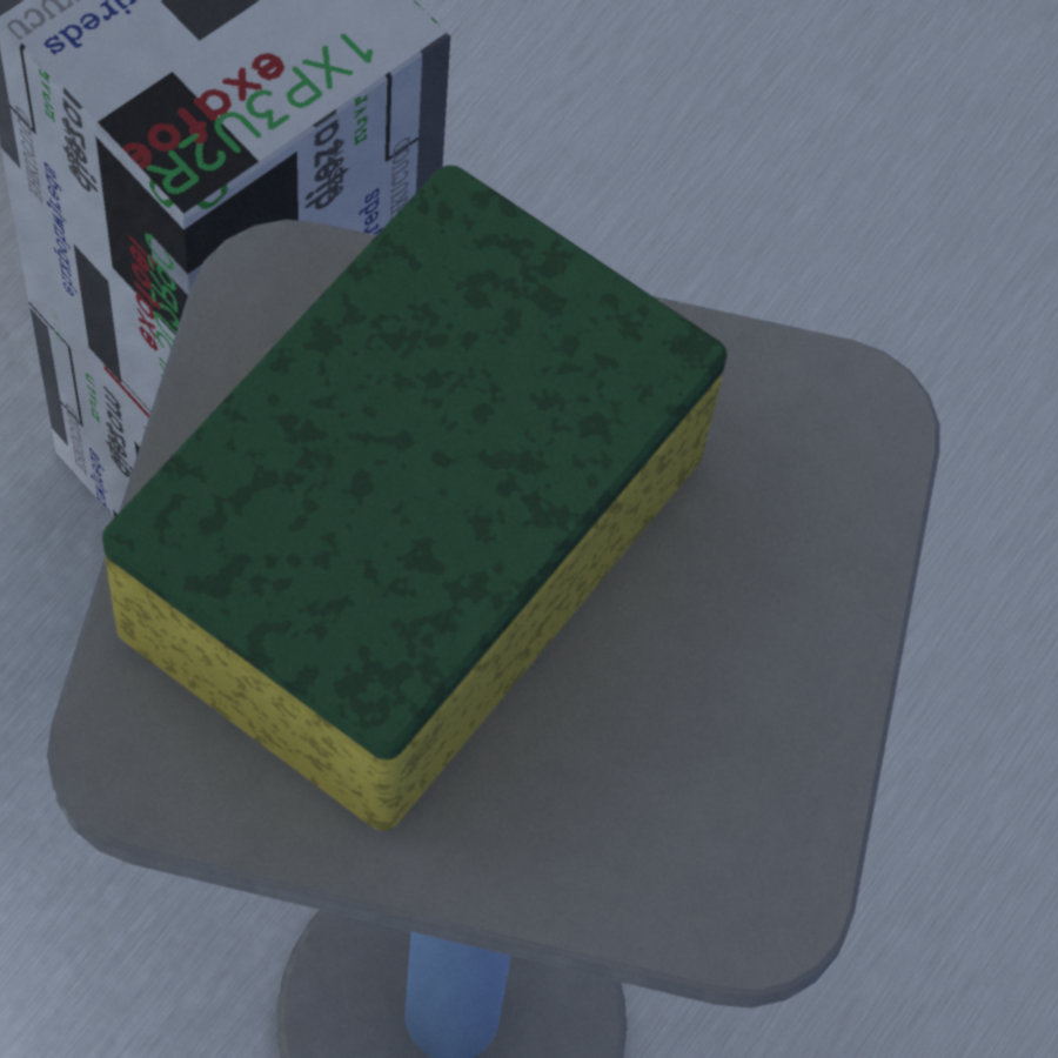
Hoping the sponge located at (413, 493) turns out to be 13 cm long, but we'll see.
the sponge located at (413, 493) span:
9.8 cm
